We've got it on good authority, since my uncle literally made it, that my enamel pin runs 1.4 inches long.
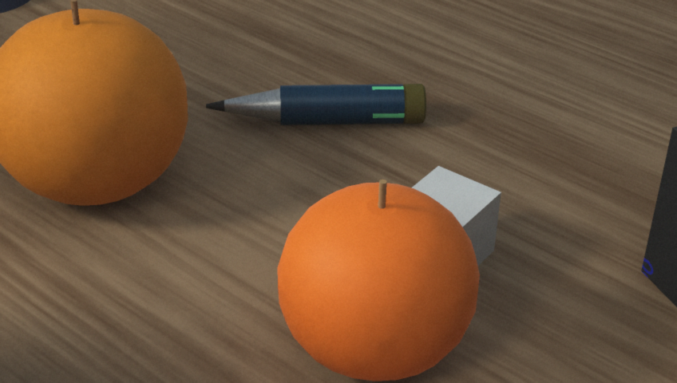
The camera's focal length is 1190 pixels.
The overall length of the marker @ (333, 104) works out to 3.9 inches.
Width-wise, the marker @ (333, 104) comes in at 0.7 inches.
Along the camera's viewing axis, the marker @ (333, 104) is 21.3 inches out.
